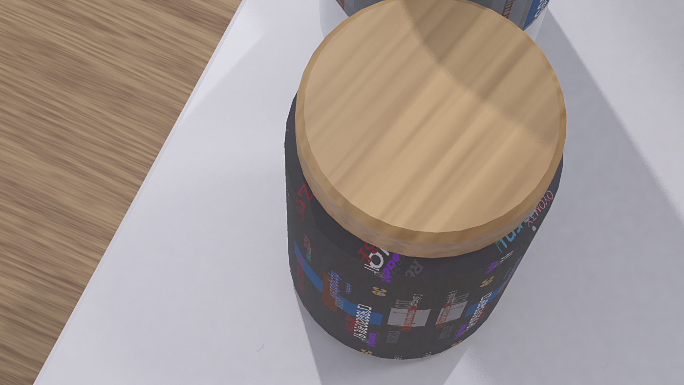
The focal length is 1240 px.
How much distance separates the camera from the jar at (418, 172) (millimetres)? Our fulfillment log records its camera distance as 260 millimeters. 260 millimeters.
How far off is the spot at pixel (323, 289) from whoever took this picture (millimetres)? 313 millimeters.
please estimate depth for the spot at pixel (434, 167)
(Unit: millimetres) 260 millimeters.
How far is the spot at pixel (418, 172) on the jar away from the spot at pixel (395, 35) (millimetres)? 32 millimeters.
